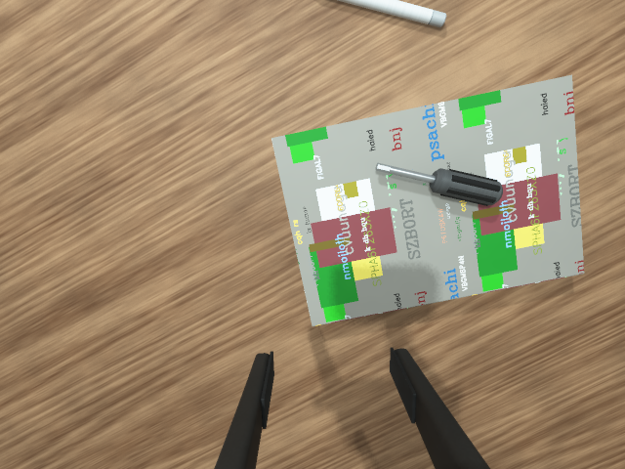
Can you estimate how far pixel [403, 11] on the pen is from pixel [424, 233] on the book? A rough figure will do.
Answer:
about 0.18 meters
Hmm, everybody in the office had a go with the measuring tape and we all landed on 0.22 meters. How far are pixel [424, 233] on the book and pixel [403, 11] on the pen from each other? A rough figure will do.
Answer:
0.22 meters
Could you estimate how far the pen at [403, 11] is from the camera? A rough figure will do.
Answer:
about 0.31 meters
